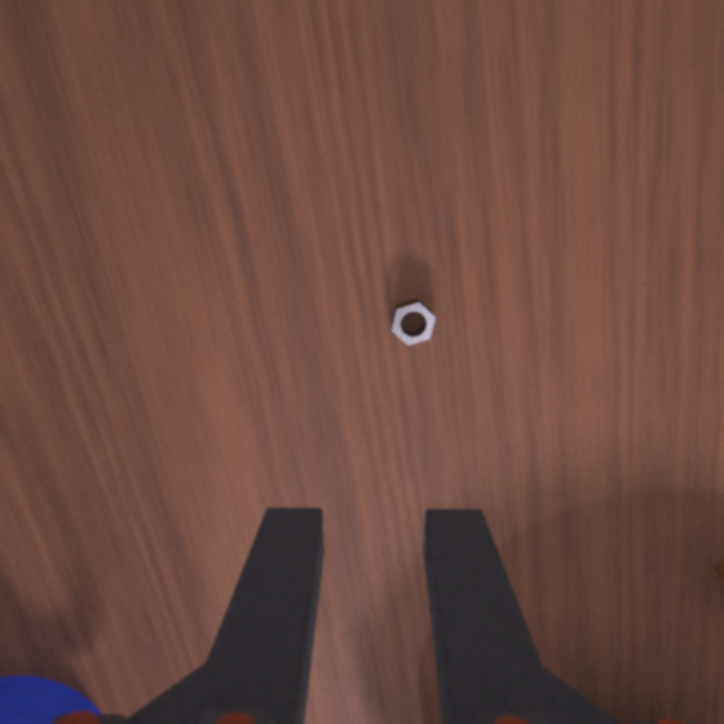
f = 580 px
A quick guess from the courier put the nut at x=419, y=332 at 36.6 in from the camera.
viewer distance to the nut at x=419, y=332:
7.5 in
